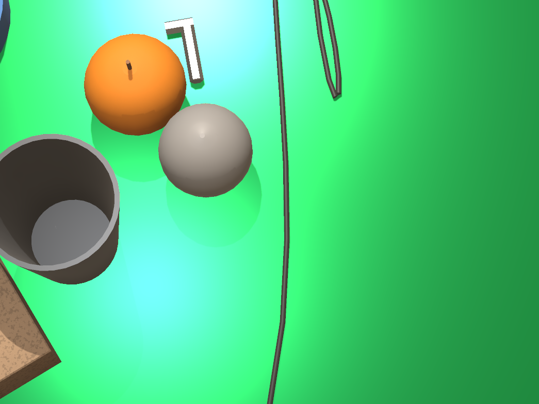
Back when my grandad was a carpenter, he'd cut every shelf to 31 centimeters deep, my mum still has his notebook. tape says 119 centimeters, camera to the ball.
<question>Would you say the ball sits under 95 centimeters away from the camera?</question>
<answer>no</answer>
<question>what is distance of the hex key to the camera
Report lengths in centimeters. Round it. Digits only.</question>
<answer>128</answer>
